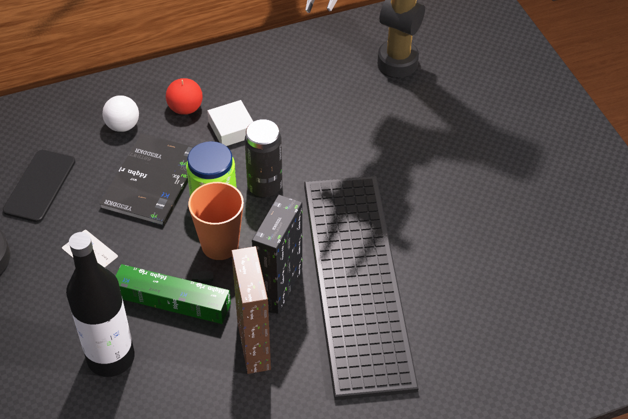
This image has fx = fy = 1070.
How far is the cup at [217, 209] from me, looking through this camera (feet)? 5.9 feet.
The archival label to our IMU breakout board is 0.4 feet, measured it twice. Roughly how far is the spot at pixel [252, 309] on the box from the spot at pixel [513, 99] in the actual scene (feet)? 2.6 feet.
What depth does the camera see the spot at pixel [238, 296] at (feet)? 5.2 feet.
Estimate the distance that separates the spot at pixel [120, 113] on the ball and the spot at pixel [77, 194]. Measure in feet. 0.6 feet.
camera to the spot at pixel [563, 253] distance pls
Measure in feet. 6 feet.
